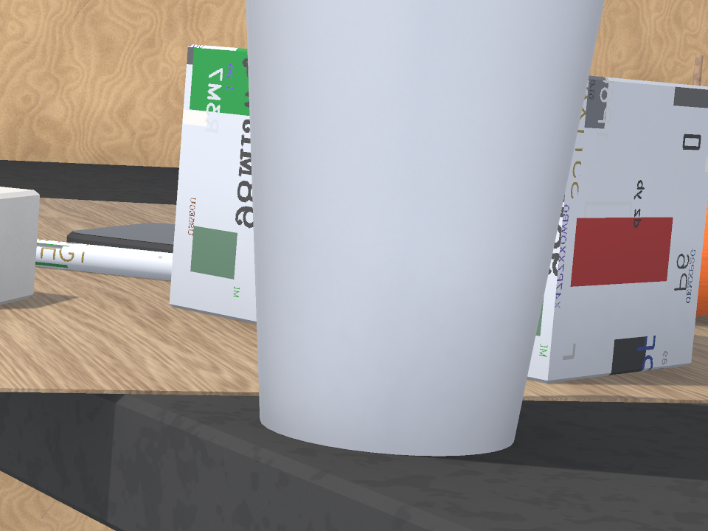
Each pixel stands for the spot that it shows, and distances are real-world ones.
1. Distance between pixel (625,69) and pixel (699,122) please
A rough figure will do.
I'd say 93 centimetres.
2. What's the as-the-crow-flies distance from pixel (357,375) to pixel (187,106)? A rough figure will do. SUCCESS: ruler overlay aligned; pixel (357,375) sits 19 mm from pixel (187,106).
Roughly 19 centimetres. The 19 mm figure must have the wrong number or unit.
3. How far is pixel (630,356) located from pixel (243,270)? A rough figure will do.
It's about 11 centimetres.
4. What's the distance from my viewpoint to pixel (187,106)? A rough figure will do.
The camera is 53 centimetres from pixel (187,106).
